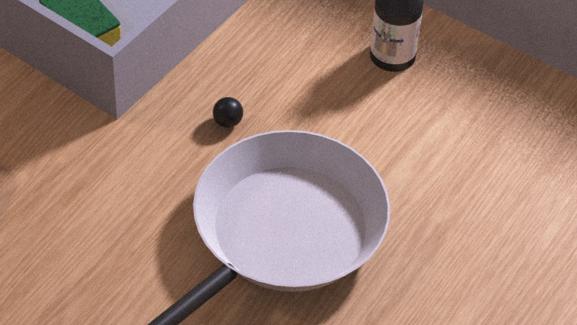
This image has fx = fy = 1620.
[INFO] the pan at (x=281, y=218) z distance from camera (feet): 6.6
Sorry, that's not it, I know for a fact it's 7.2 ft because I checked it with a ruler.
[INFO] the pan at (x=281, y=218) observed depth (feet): 7.2
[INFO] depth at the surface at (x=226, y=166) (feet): 7.3
